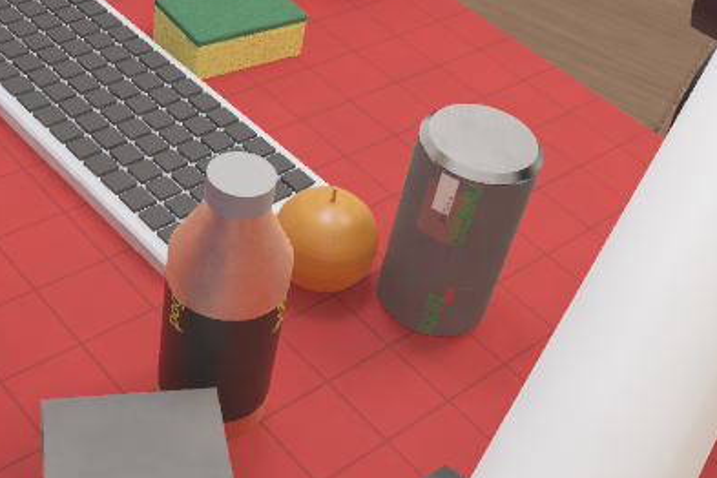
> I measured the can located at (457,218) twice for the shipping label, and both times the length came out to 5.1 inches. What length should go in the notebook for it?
5.1 inches.
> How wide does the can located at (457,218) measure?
2.5 inches
